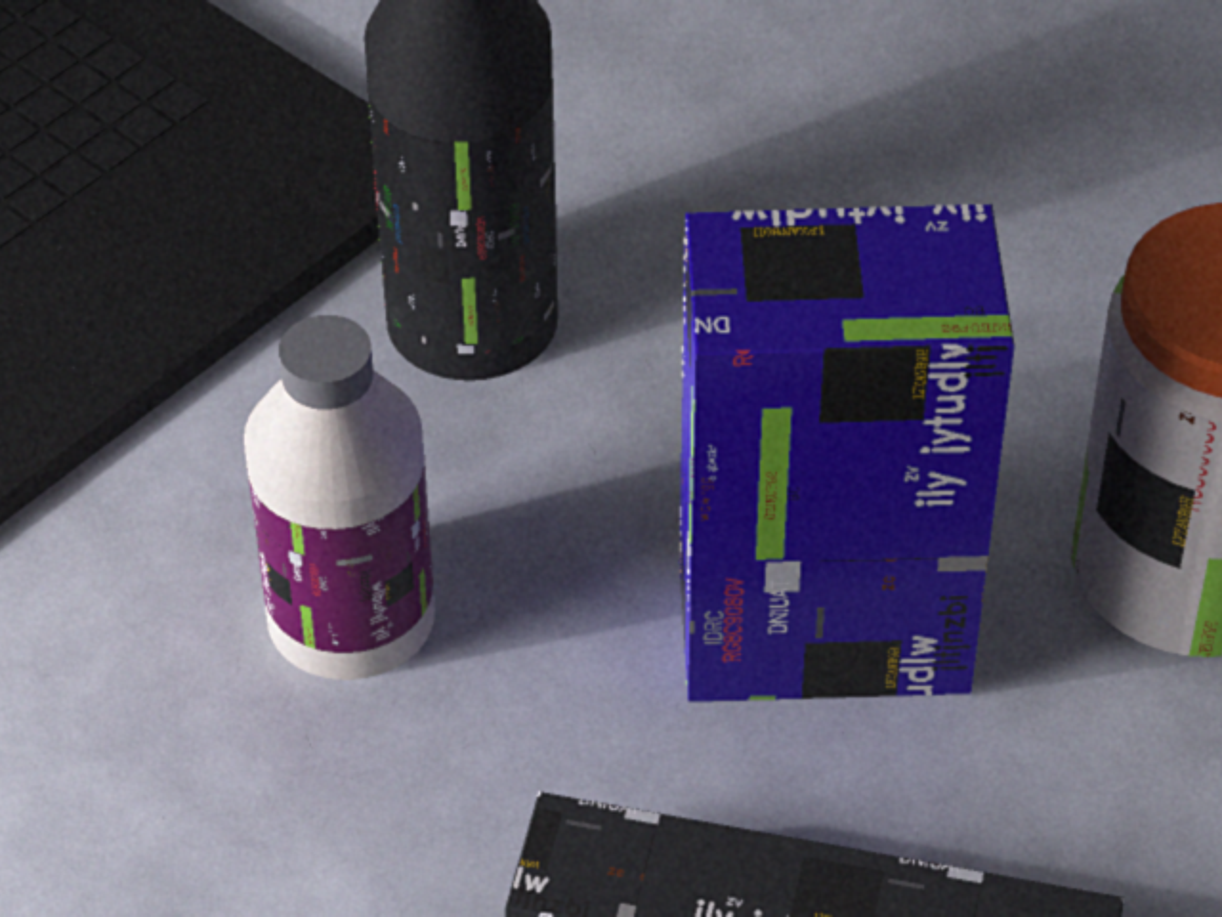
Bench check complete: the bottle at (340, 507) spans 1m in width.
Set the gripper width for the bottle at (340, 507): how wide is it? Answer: Roughly 0.058m. The 1m figure must have the wrong number or unit.
